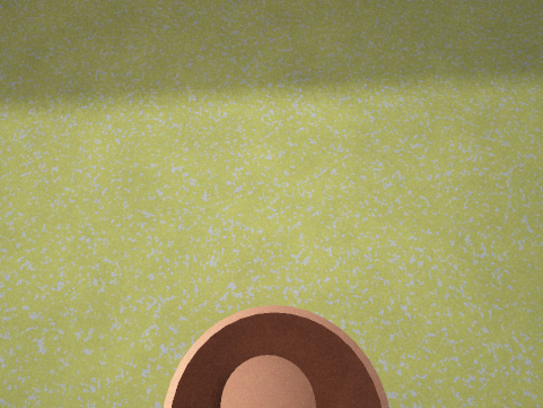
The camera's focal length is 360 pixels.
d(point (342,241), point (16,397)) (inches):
8.9
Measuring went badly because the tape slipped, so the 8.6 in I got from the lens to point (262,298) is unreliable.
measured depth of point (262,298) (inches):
9.4
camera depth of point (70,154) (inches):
10.9
